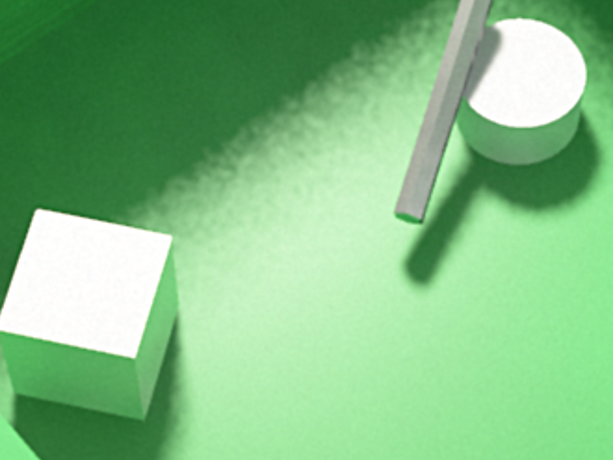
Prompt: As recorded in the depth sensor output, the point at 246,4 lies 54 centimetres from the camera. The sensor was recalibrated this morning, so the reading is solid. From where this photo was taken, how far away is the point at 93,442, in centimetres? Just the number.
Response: 49

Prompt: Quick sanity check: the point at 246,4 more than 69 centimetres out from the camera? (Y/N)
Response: N.

